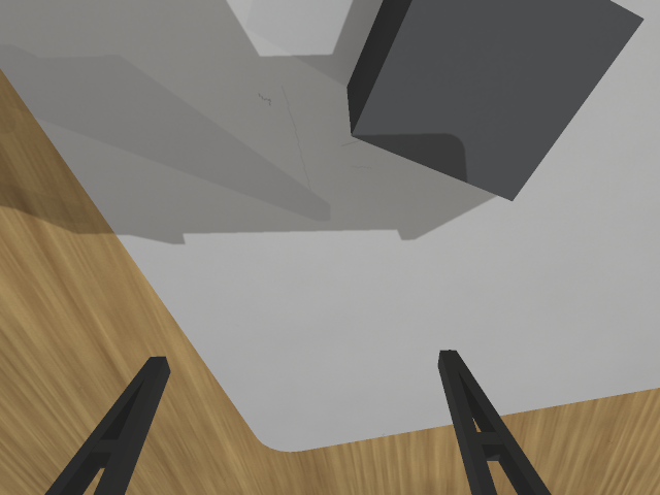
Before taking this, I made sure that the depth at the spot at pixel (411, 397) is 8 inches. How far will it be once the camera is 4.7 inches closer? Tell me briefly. Going by the figure you gave, it's 3.3 inches.
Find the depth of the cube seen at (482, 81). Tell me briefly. That's 3.4 inches.
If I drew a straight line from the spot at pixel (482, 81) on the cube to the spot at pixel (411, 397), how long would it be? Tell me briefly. It comes to 6.1 inches.
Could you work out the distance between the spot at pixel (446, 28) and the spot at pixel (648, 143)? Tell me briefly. Straight line: 3.7 inches.
